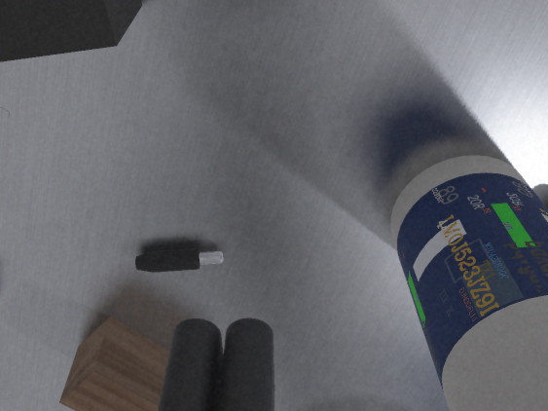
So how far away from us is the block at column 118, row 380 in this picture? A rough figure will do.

Around 27 cm.

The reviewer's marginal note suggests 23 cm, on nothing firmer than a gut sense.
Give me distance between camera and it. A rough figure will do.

Around 27 cm.

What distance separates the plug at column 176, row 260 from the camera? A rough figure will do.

Around 26 cm.

